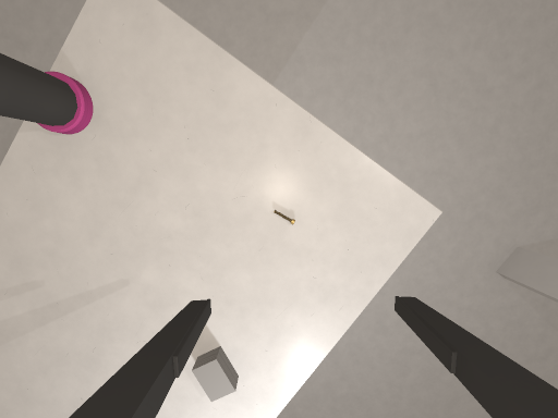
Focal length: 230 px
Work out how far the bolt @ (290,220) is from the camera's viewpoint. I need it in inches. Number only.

16

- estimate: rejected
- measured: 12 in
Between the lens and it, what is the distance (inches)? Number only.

12

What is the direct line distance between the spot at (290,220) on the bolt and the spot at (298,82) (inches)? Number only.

32

